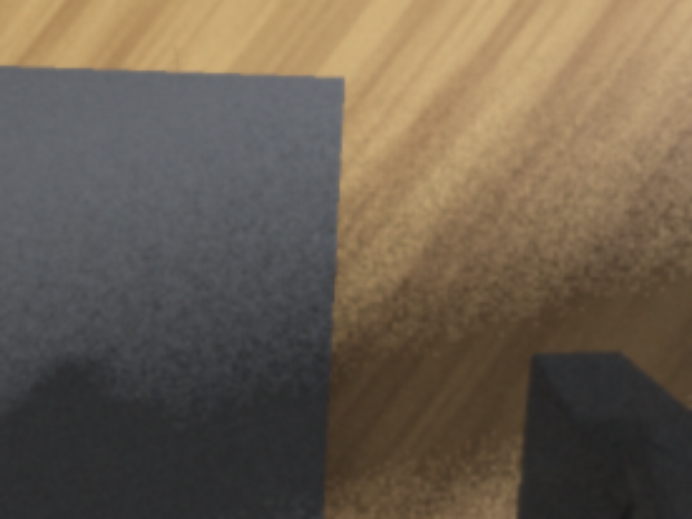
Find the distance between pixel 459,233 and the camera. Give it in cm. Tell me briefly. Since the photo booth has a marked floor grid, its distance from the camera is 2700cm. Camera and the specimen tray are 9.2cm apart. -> That 2700cm doesn't fit this picture. I'd estimate 24.6cm.
